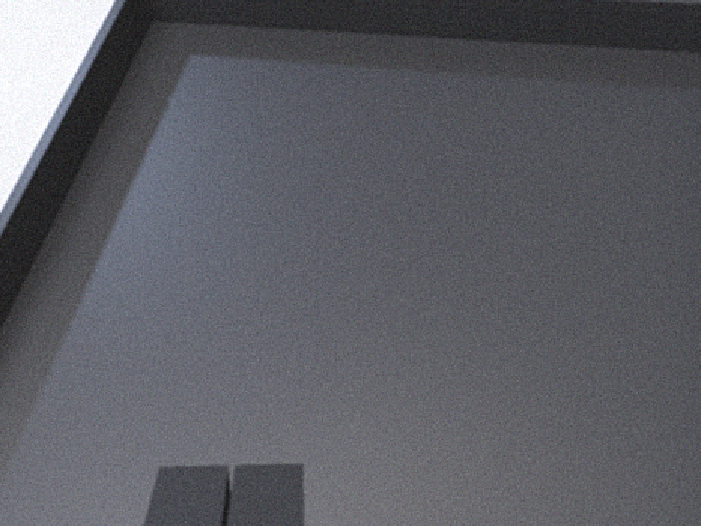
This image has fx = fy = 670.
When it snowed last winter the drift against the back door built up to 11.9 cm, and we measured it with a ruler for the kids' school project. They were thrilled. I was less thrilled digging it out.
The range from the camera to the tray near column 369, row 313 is 16.5 cm.
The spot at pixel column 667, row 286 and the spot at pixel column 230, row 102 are 13.1 cm apart.
